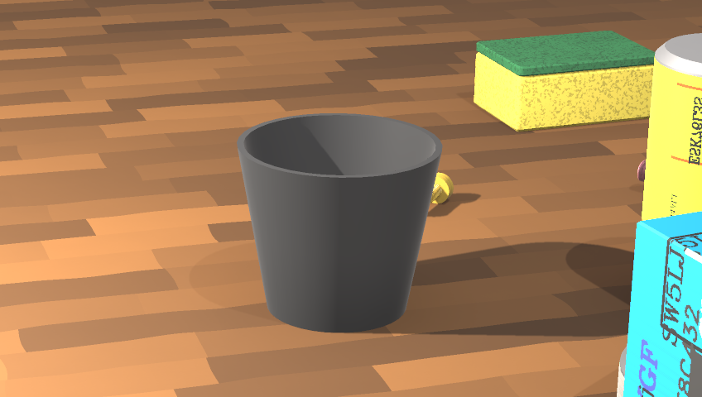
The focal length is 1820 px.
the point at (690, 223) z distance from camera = 589 mm
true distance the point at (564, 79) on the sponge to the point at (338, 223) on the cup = 342 mm
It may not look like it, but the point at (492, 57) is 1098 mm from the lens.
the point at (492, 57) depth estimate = 1098 mm
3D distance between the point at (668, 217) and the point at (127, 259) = 357 mm
